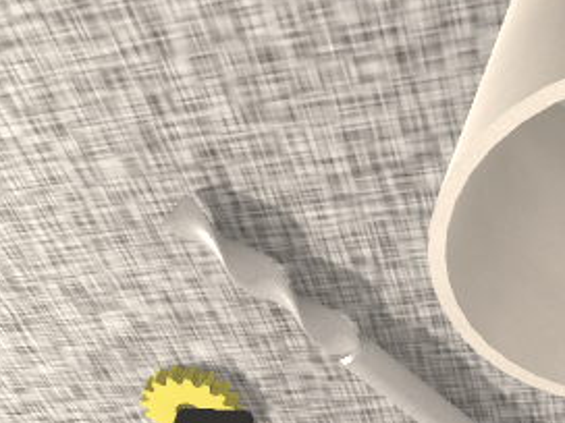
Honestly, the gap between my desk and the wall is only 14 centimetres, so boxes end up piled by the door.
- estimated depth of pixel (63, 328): 32 centimetres
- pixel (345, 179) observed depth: 25 centimetres
